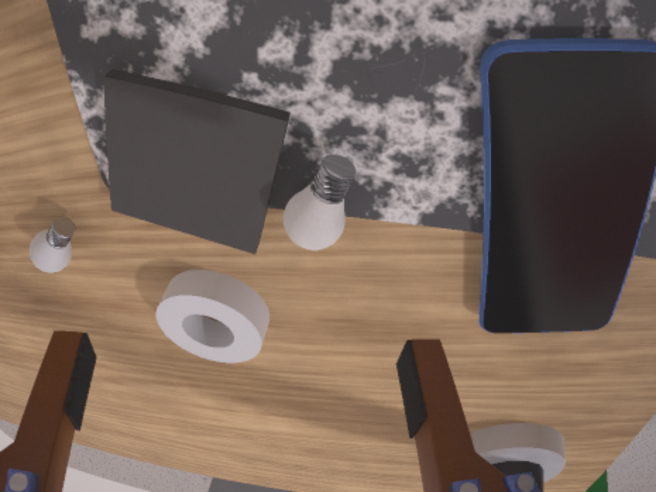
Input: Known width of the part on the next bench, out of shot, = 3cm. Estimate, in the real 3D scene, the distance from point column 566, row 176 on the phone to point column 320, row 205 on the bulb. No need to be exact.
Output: The straight-line distance between point column 566, row 176 on the phone and point column 320, row 205 on the bulb is 10cm.
